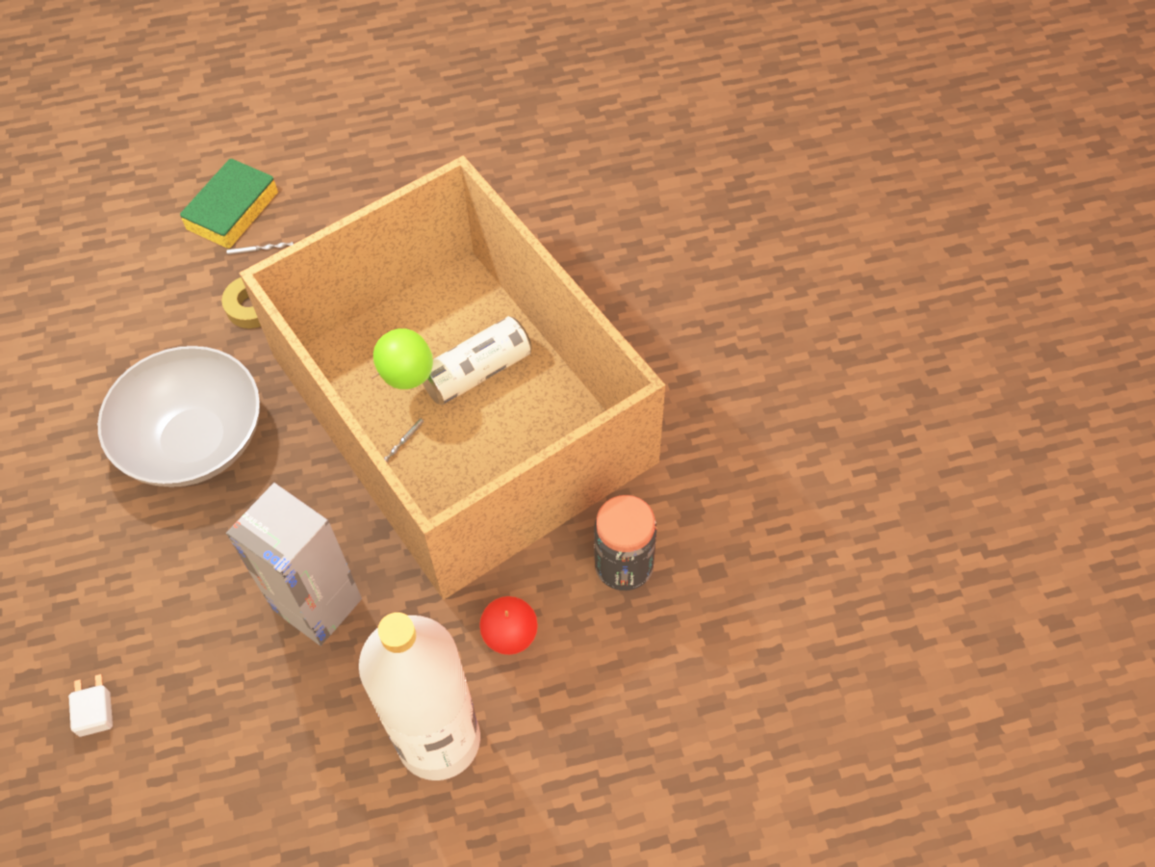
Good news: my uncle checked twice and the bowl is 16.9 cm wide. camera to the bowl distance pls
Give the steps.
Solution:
Actual size = 16.9 cm (your figure)
Edges: (105, 454), (253, 380)
Size in pixels = √((253 − 105)² + (454 − 380)²) = 165 px
Focal length ≈ 1240 px
Depth = focal length × actual size / size in pixels = 1240 × 16.9 / 165 = 127.0 cm
